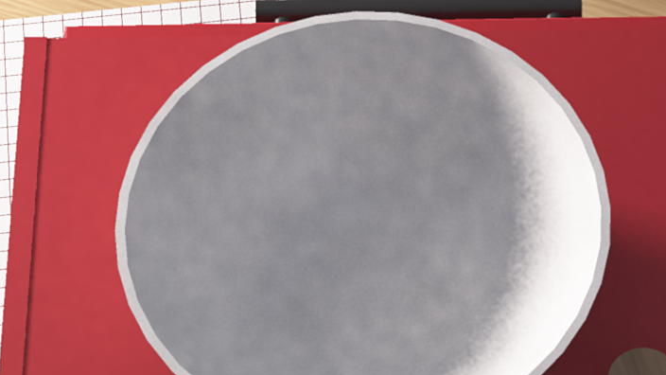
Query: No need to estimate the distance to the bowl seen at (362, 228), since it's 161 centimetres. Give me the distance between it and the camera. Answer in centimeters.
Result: 161 centimeters.
